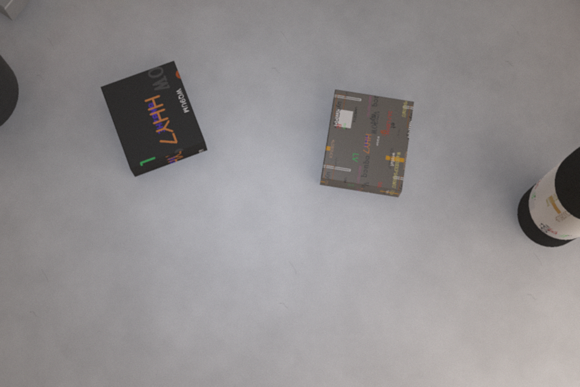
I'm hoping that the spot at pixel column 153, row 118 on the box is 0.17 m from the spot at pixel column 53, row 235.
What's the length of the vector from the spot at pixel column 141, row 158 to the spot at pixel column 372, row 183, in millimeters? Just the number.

208

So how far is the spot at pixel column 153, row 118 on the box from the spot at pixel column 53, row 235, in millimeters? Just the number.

139

